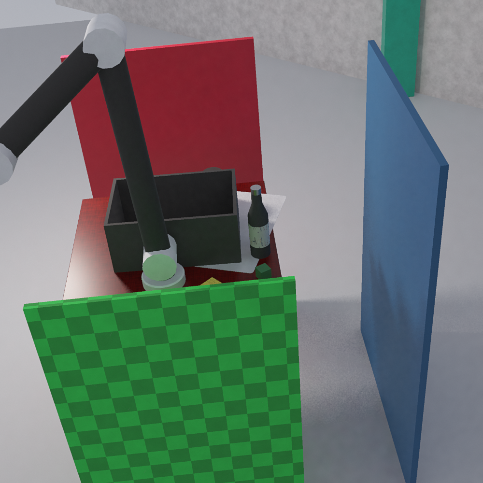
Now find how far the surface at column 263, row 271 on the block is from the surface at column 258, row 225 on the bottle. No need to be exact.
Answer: About 14 centimetres, straight-line.
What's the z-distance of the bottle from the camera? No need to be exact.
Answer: The bottle sits about 210 centimetres away.
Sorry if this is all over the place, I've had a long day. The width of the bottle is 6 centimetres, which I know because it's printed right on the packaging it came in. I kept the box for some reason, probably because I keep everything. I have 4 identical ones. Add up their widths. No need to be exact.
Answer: That would be 24 centimetres.
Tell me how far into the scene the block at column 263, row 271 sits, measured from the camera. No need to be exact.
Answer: The camera is 218 centimetres from the block at column 263, row 271.
